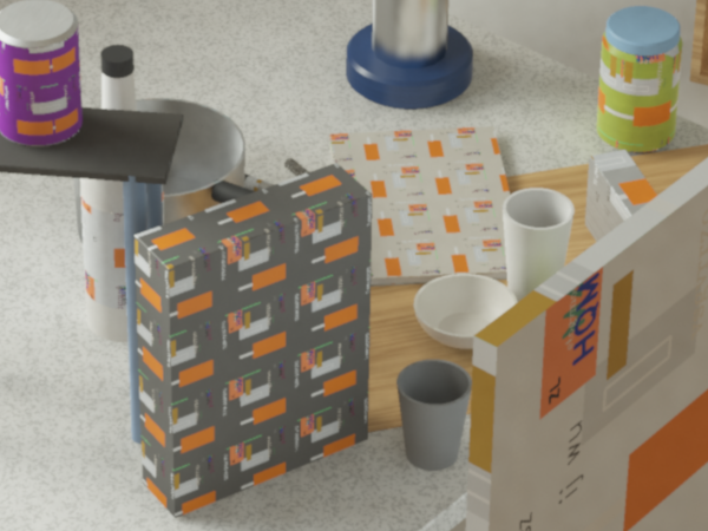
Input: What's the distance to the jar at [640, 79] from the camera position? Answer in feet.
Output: Around 11 feet.
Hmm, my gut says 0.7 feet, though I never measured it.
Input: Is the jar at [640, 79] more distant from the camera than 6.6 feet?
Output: yes
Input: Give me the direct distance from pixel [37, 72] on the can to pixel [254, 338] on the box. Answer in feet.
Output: My estimate is 1 foot.
